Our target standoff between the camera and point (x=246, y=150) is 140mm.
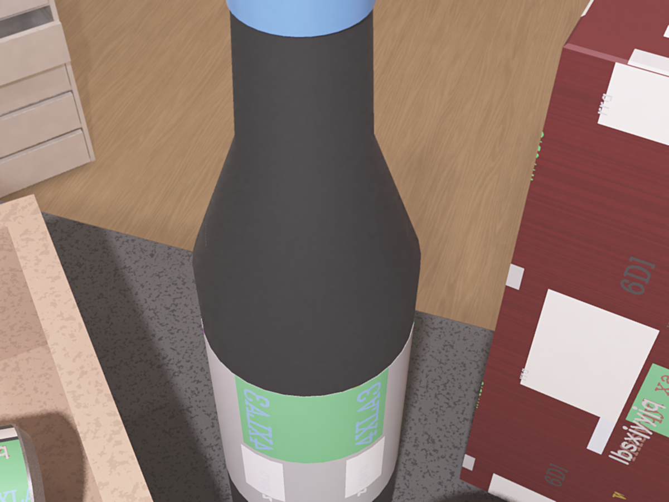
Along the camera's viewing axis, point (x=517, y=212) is 1749mm out.
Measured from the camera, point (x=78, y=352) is 283mm away.
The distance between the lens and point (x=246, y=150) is 190mm.
